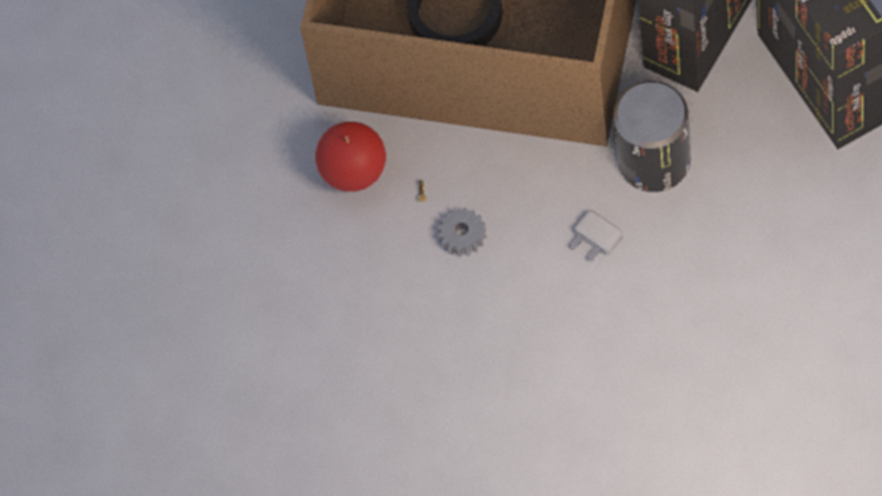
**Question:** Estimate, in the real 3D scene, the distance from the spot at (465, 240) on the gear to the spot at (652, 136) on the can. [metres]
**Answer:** 0.22 m

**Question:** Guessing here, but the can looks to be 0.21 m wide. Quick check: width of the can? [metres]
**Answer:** 0.07 m

